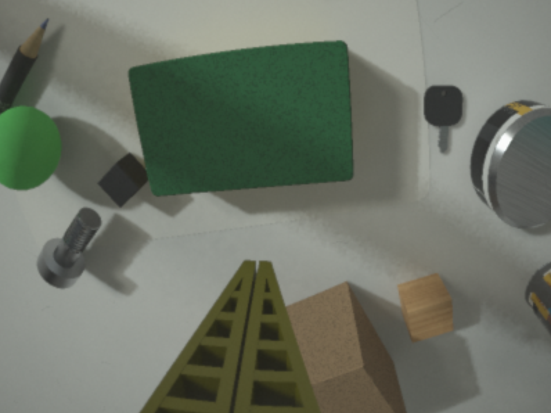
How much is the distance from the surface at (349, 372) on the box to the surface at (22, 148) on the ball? 9.3 inches
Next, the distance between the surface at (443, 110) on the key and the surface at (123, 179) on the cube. 8.1 inches
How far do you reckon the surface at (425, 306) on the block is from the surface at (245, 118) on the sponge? 7 inches
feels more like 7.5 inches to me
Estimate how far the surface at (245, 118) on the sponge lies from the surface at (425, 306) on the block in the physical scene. 7 inches
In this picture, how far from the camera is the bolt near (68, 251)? 9.3 inches
